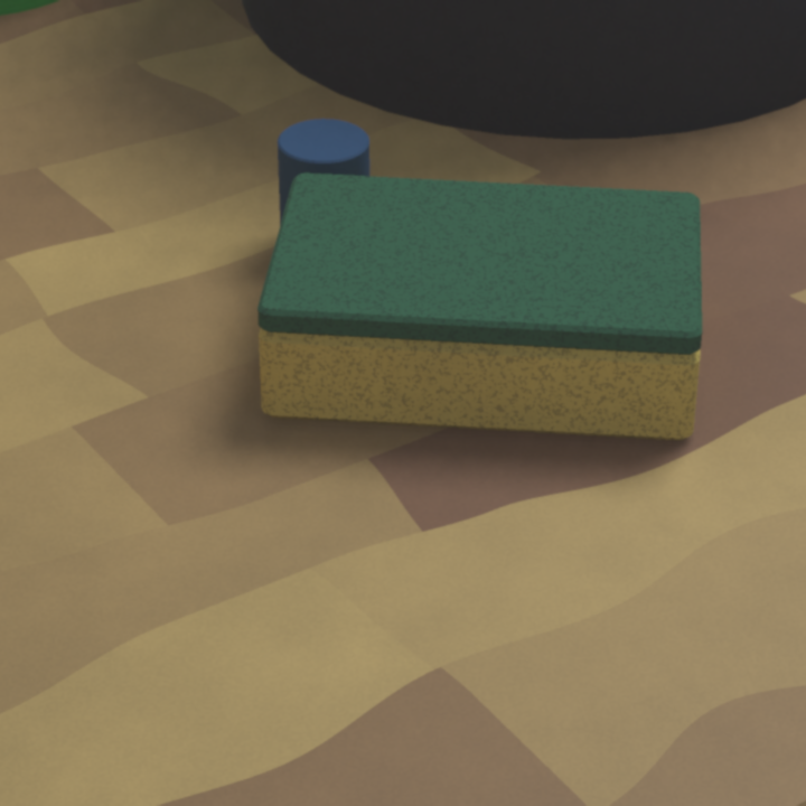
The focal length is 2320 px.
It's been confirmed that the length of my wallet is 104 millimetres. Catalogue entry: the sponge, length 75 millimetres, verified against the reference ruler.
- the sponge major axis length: 75 millimetres
